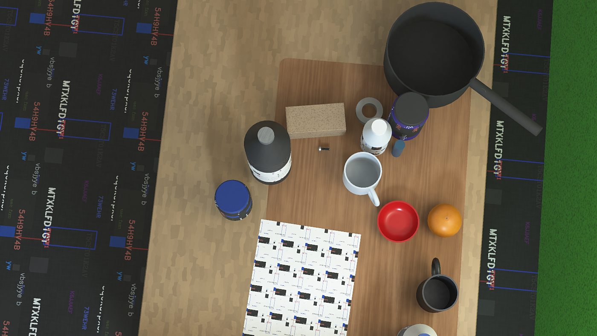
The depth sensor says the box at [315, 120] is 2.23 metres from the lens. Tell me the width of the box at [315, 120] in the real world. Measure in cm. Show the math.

Depth: about 223.0 cm (your figure)
Endpoints: (314, 105), (317, 136)
Size in pixels = sqrt((317 - 314)^2 + (136 - 105)^2) = 31 px
Focal length: about 1060 px
Physical size = depth * size in pixels / focal length = 223.0 * 31 / 1060 = 6.5 cm
